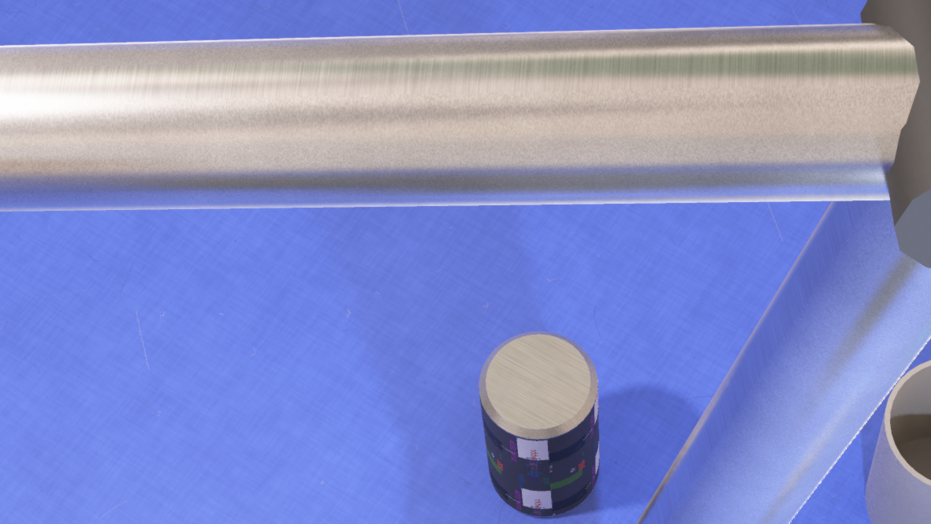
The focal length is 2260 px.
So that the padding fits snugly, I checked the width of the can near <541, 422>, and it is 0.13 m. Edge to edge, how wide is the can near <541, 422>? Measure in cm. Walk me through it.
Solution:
Actual size = 13.0 cm (given)
There's nothing to calculate: the width is 13.0 cm.
